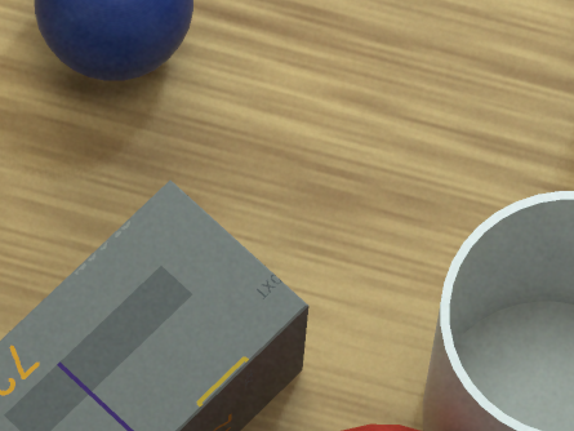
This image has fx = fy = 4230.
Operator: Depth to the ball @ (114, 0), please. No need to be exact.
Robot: roughly 1.5 metres
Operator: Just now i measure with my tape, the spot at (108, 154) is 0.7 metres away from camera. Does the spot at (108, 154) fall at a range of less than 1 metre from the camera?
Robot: yes
